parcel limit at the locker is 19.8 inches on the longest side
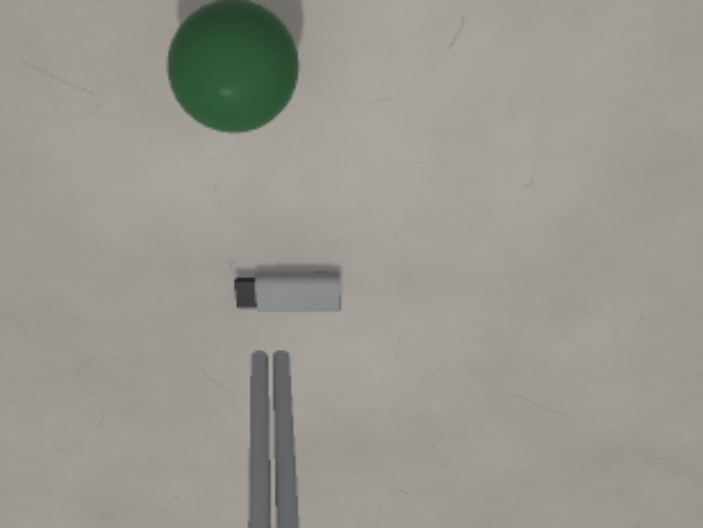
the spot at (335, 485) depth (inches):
14.7
